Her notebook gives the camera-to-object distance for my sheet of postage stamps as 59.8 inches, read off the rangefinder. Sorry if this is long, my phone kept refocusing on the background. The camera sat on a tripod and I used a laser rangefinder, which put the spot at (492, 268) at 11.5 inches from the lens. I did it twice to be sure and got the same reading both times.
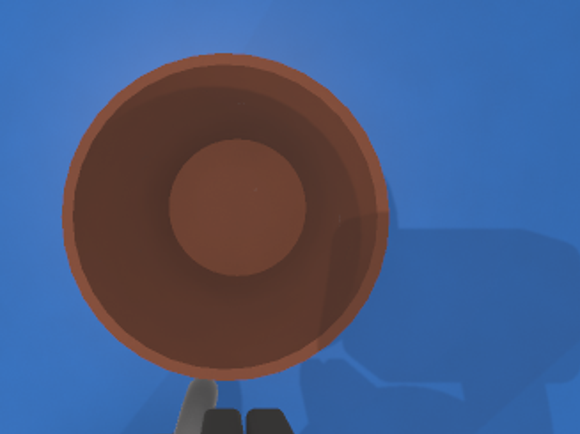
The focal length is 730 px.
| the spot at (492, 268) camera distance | 11.5 inches |
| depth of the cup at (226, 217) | 11.2 inches |
